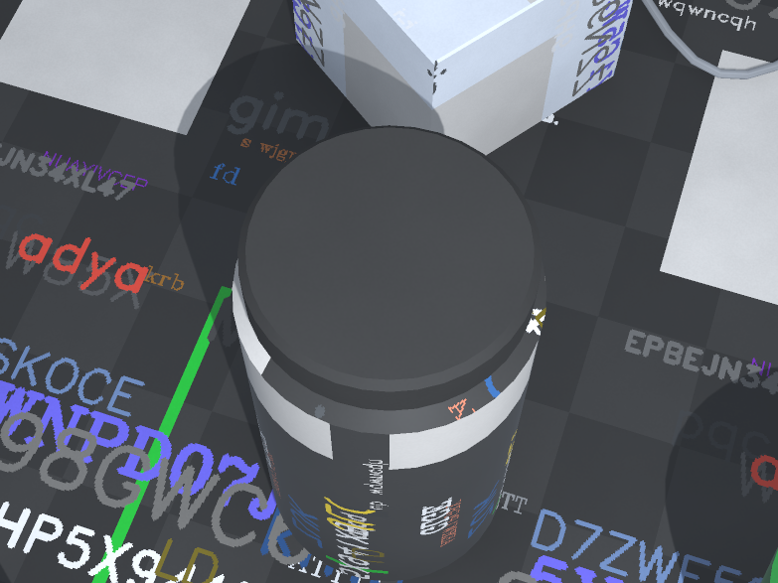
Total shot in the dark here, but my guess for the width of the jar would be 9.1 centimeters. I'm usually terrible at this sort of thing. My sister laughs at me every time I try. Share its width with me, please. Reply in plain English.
Width-wise, the jar comes in at 7.4 centimeters.
